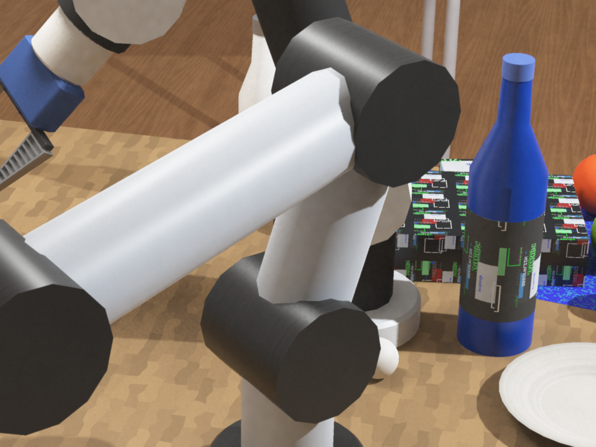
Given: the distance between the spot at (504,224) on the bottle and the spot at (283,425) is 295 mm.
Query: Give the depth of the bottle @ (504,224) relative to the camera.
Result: 1346 mm
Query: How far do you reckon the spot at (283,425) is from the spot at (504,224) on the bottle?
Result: 295 mm
